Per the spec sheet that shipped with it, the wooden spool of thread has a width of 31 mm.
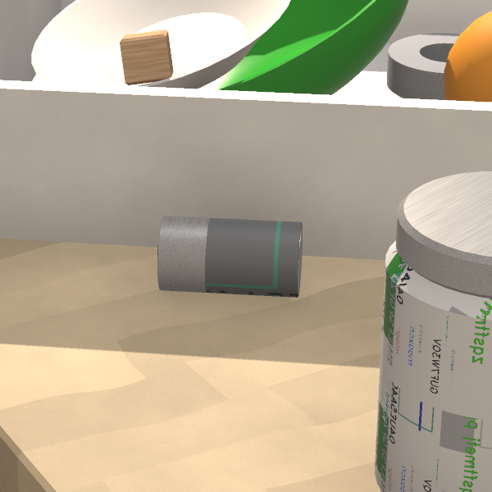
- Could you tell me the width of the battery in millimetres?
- 32 mm
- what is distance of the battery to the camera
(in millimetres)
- 787 mm
